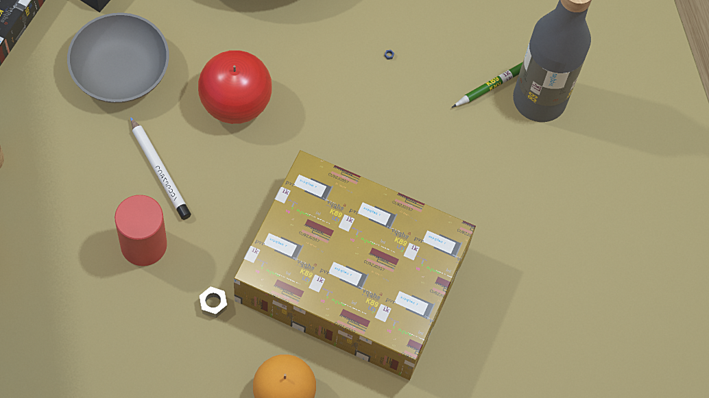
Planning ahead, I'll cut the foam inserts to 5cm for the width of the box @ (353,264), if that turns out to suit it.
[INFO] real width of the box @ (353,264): 20cm.
